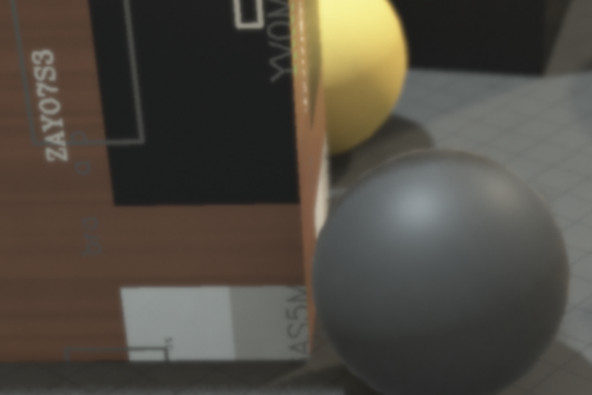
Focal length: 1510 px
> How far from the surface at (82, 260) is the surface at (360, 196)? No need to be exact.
Just about 2 inches.
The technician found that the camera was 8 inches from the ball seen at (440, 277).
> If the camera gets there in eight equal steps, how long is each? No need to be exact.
That comes to 1 inch.
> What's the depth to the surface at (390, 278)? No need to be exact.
It's 8 inches away.
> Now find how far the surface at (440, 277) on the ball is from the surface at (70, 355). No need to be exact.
I get 3 inches.
